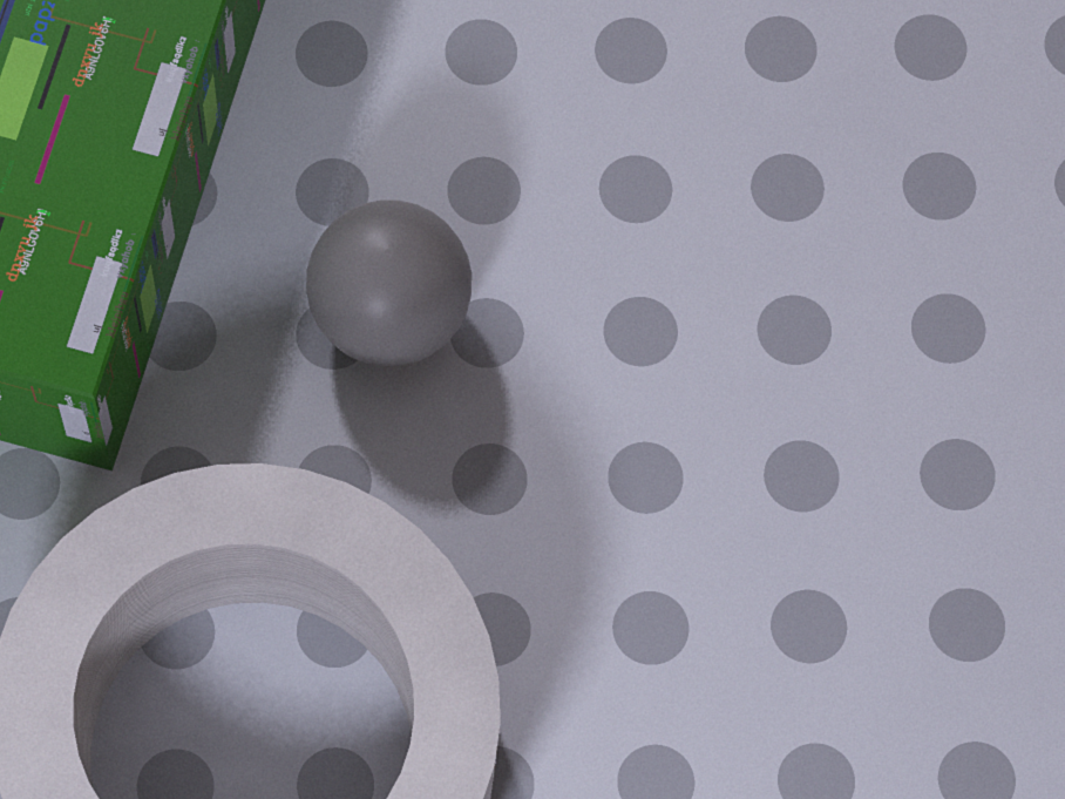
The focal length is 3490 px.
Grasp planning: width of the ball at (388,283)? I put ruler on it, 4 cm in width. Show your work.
Physical size ≈ 4.0 cm (as stated)
Answer: 4.0 cm
